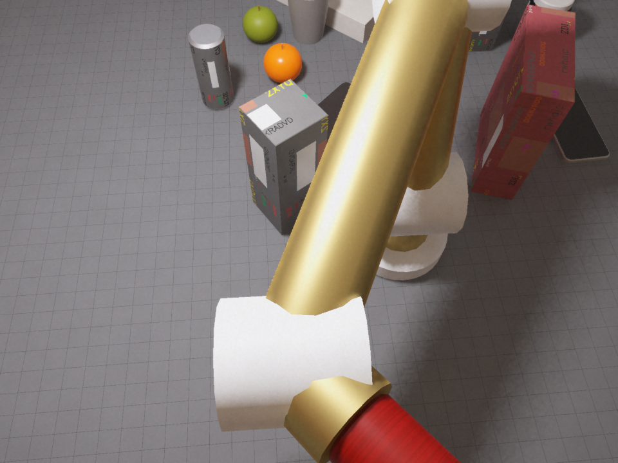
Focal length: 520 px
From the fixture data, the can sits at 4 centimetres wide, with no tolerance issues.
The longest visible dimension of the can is 11 centimetres.
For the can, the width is 4 centimetres.
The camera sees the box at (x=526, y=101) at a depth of 48 centimetres.
